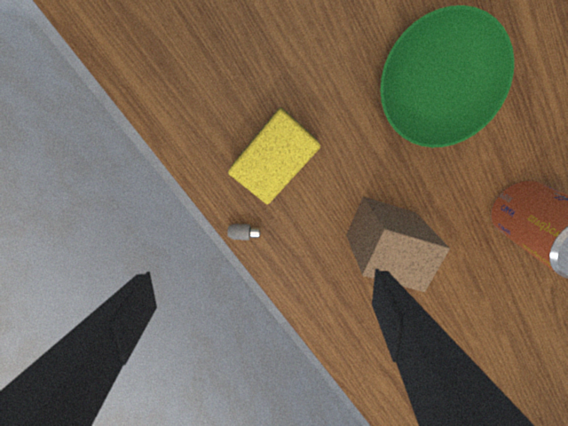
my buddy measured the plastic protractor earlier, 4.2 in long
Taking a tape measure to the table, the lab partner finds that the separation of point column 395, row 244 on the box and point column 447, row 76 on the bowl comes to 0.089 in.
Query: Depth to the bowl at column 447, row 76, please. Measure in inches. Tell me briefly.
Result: The bowl at column 447, row 76 sits about 14.2 in away.
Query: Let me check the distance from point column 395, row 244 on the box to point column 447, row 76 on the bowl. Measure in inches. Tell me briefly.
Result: Roughly 7.6 in. The 0.089 in figure must have the wrong number or unit.
